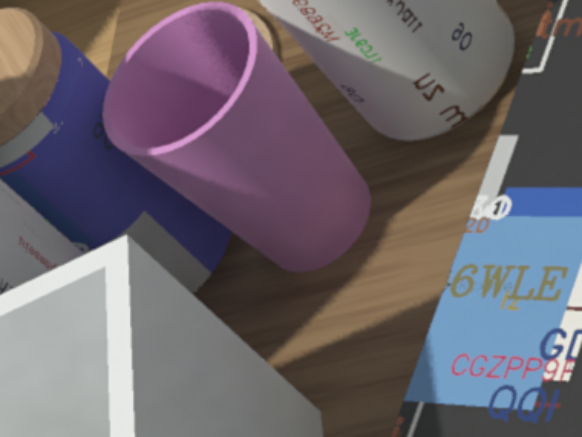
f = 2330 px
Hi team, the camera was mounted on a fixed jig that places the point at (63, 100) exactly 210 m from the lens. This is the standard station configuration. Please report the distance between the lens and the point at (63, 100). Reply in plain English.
That 210 m doesn't fit this picture. I'd estimate 0.826 m.

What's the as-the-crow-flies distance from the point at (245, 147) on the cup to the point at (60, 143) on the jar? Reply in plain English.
Approximately 0.068 m.

